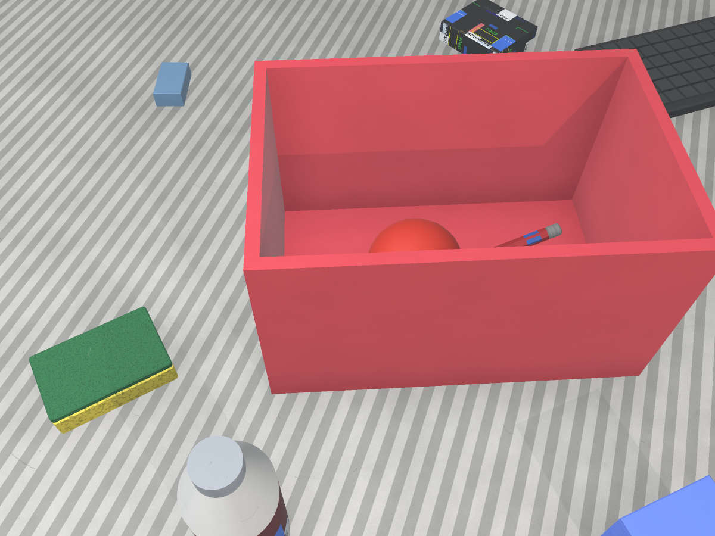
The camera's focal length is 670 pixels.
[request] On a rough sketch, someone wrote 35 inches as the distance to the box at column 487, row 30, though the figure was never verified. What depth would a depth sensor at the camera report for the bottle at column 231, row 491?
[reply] around 14.3 inches
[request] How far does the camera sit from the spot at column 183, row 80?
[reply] around 29.1 inches
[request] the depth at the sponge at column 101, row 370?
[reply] around 20.5 inches
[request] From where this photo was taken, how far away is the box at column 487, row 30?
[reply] around 30.8 inches
